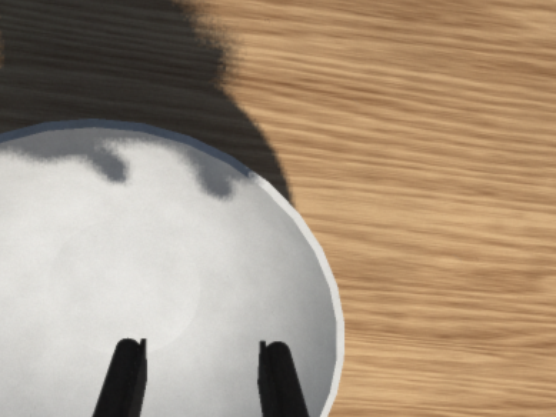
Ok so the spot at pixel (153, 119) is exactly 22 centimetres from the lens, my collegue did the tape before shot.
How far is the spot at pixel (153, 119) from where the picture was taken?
22 centimetres.
